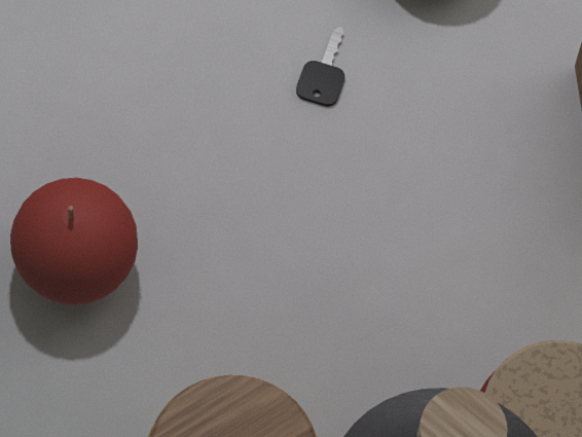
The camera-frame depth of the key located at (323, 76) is 124 centimetres.
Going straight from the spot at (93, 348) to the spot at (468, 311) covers 18 centimetres.
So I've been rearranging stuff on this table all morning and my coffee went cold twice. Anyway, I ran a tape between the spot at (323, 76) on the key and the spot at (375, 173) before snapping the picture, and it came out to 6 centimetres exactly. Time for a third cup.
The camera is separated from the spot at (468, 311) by 121 centimetres.
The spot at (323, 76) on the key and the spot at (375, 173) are 6 centimetres apart.
